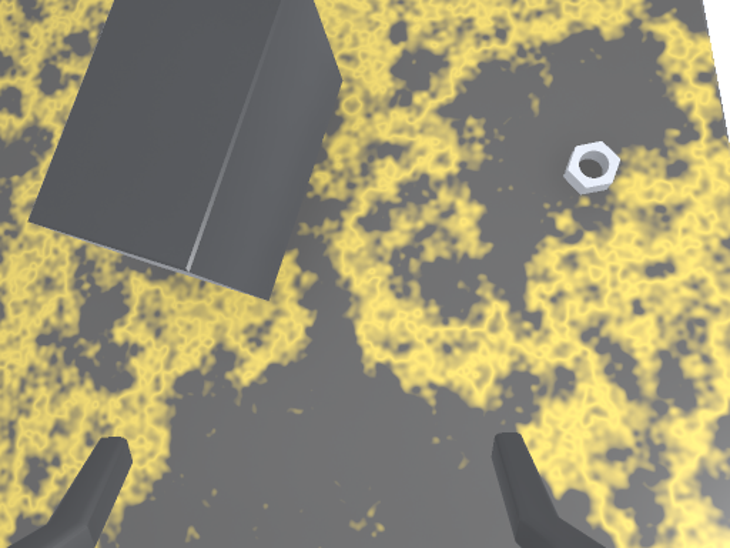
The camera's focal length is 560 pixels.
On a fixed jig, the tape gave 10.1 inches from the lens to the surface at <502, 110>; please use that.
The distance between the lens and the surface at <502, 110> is 10.1 inches.
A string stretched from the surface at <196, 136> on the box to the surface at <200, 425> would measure 5.3 inches.
